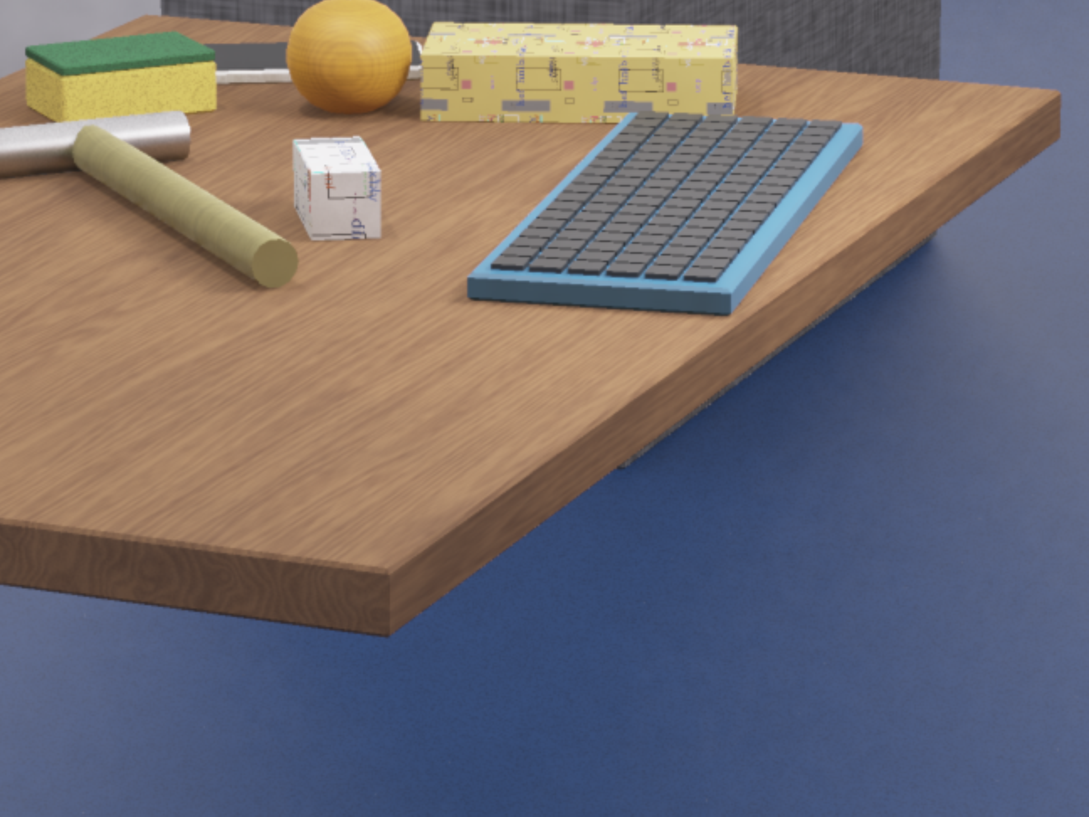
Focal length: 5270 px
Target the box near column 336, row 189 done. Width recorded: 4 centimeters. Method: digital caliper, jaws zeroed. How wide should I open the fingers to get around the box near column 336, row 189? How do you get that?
Real size ≈ 4.0 cm (your figure)
No estimate is needed, so the answer is 4.0 cm.
